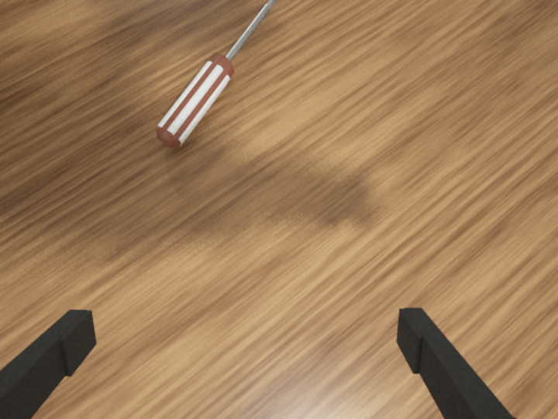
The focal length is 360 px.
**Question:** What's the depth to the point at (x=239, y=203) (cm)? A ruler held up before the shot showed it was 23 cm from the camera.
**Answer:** 23 cm.

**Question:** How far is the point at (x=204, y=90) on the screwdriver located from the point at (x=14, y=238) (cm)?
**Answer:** 14.8 cm.

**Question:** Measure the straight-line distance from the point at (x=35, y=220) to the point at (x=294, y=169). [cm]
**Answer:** 16.5 cm.

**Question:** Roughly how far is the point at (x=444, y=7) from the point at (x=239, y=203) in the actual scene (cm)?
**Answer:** 22.2 cm.

